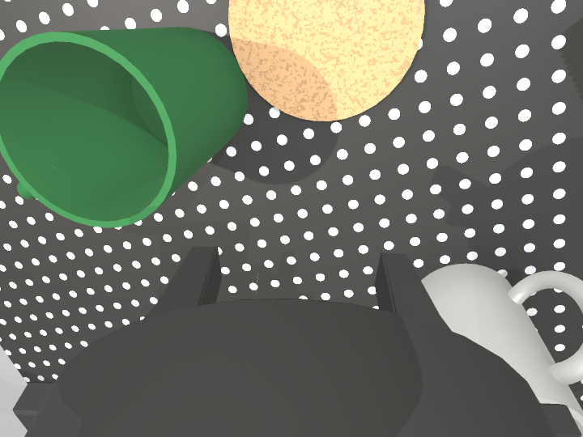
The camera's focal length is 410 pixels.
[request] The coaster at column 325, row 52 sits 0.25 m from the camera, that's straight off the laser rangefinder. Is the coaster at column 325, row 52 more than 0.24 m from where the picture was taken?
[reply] yes
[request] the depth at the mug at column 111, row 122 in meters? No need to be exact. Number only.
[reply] 0.25
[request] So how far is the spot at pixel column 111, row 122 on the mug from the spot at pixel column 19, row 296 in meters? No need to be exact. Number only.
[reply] 0.24
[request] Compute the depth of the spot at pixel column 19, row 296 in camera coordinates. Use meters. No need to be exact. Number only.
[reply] 0.39
